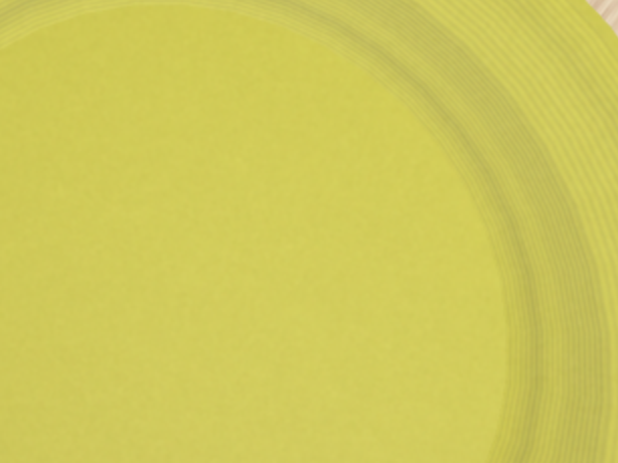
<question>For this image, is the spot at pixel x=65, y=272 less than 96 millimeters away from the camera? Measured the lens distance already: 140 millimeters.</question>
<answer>No</answer>
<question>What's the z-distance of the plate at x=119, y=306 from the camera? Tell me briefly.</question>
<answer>In camera coordinates, the plate at x=119, y=306 has a depth of 141 millimeters.</answer>
